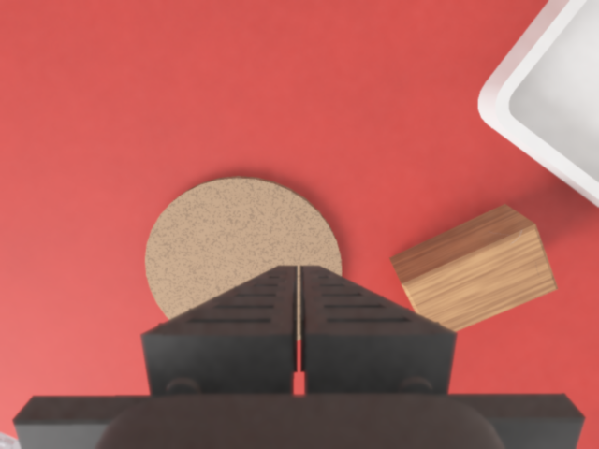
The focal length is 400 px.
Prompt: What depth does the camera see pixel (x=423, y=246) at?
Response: 7.7 in

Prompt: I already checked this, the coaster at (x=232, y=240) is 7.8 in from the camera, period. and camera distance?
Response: 7.8 in

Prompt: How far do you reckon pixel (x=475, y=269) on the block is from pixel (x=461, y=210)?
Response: 1.4 in

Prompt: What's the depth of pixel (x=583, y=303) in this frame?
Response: 8.5 in

